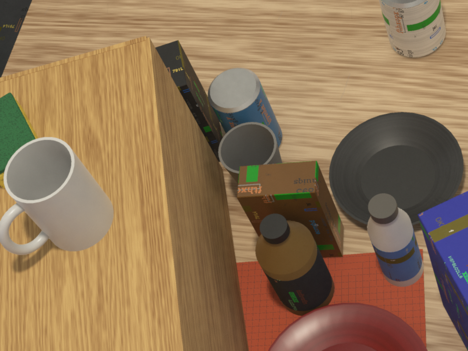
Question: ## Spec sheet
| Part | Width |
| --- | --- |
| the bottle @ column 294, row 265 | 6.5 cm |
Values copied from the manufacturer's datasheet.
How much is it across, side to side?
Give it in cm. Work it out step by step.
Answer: Actual span ~ 6.5 cm, as given
So the width is 6.5 cm.
